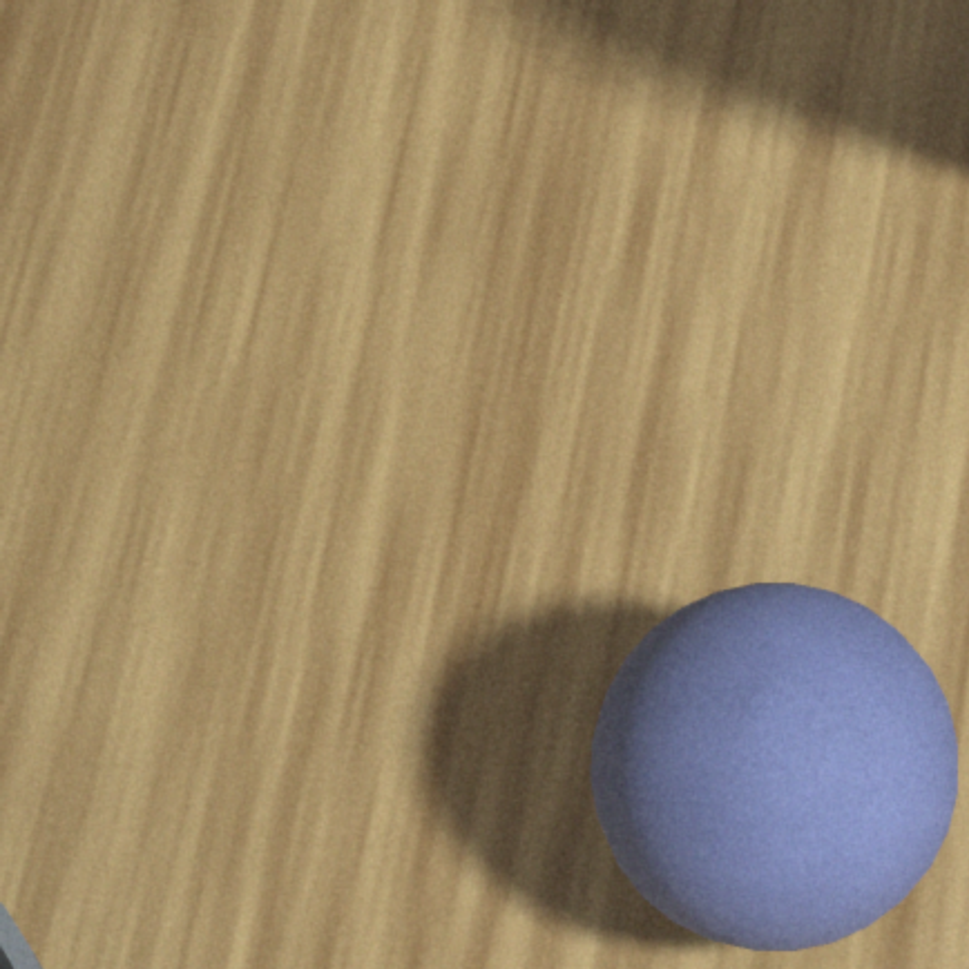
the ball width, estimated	5.5 cm
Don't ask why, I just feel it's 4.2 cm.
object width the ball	5.5 cm
